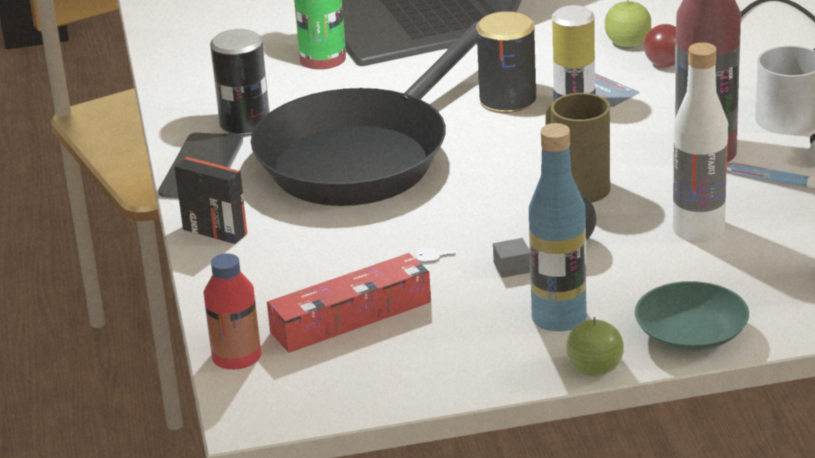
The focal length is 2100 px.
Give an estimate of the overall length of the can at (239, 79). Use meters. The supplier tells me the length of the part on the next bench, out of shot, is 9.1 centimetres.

0.13

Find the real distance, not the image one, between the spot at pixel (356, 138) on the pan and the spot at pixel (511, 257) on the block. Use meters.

0.37

